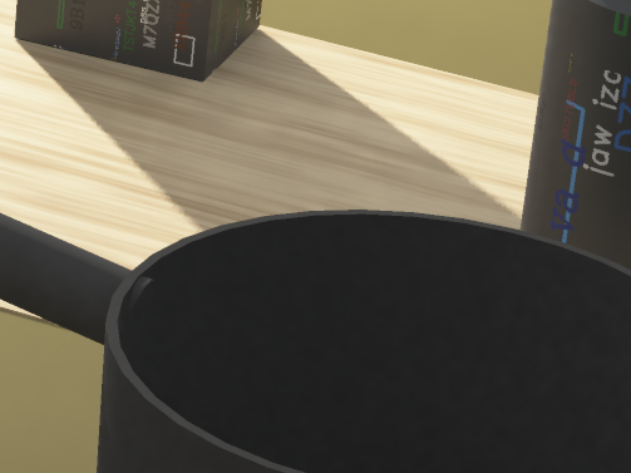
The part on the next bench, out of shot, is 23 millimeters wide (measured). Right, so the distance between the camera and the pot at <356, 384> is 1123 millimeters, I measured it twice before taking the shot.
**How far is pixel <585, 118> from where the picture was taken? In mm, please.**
About 1212 millimeters

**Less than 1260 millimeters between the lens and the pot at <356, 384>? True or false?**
True

